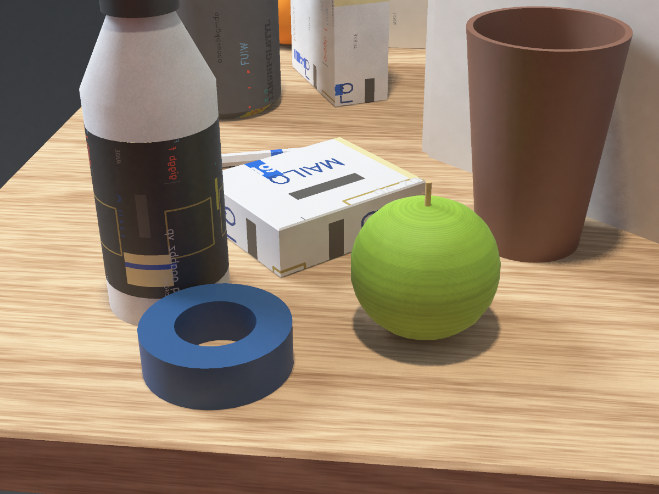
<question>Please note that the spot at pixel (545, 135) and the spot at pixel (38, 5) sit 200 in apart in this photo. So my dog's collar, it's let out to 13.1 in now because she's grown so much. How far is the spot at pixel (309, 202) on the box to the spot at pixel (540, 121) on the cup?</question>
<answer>5.3 in</answer>
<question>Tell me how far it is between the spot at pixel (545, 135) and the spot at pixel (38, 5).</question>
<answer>200 in</answer>
